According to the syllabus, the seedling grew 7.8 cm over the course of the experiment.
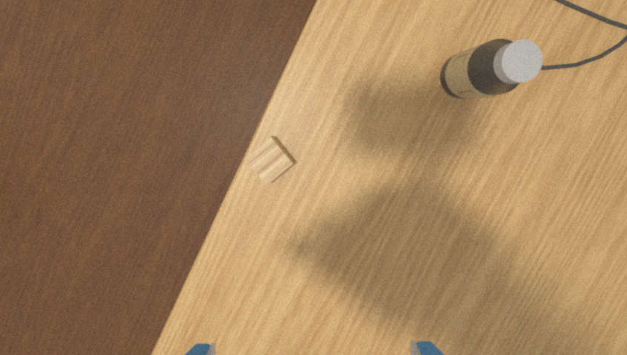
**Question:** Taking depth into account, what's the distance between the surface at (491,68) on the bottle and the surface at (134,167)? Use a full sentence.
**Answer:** In the real scene, the surface at (491,68) on the bottle and the surface at (134,167) are separated by 116.8 cm, point to point.

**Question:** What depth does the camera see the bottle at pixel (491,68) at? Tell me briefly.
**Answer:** The bottle at pixel (491,68) sits 32.1 cm from the camera.

